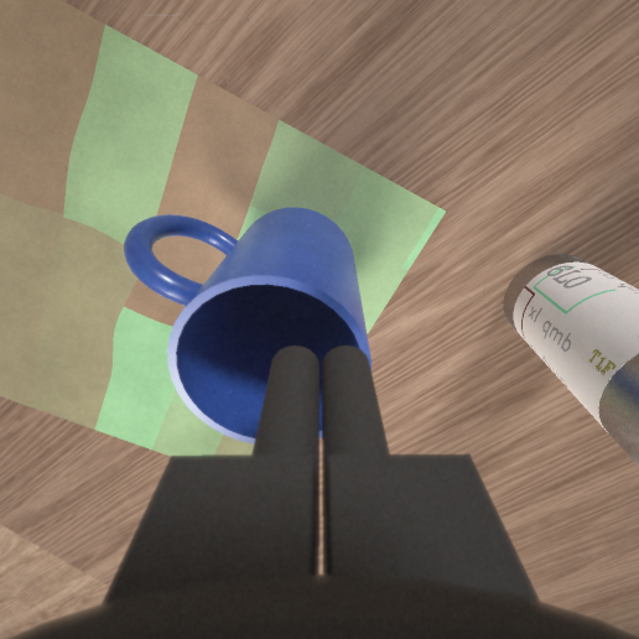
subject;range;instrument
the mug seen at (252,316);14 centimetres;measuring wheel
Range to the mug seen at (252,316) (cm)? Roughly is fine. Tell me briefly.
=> The mug seen at (252,316) sits 14 centimetres from the camera.
